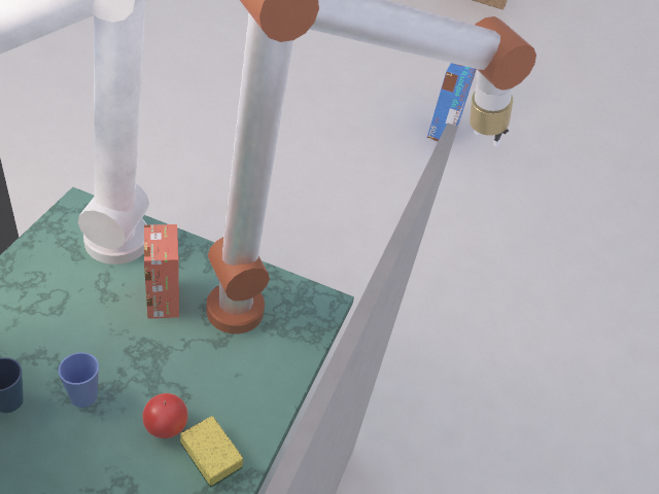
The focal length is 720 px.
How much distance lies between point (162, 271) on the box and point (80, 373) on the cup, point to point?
9.3 inches

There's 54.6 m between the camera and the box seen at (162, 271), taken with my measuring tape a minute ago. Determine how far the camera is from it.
It looks closer to 54.6 inches, so I'd double-check that 54.6 m.

